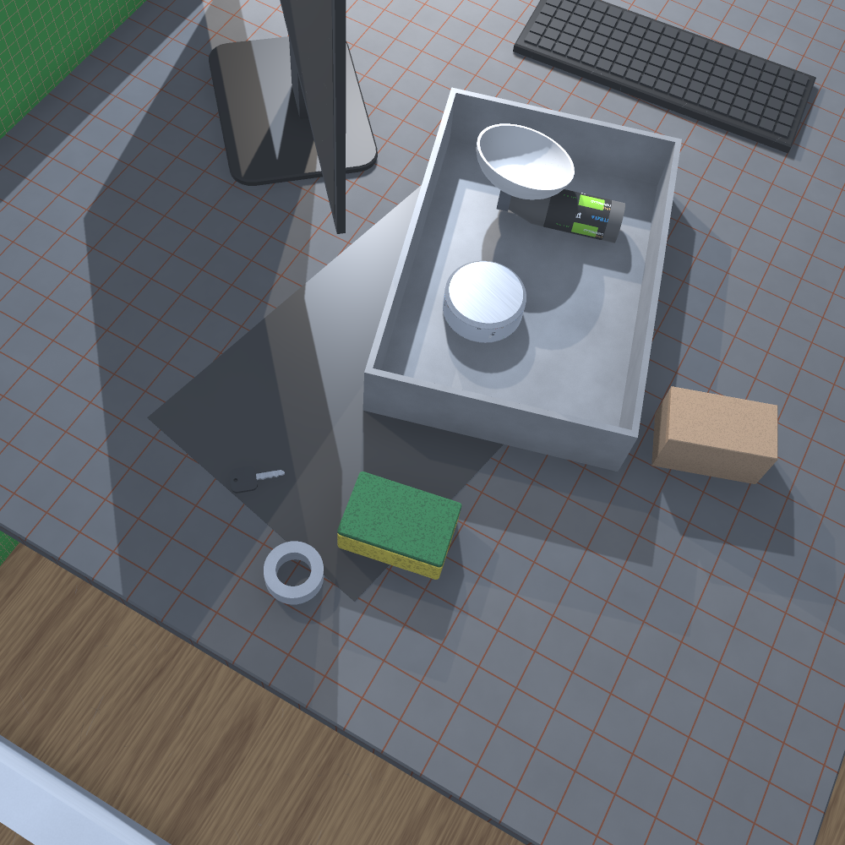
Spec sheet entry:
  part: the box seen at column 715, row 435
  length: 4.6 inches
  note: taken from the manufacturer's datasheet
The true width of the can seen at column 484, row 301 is 3.2 inches.
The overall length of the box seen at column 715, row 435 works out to 4.6 inches.
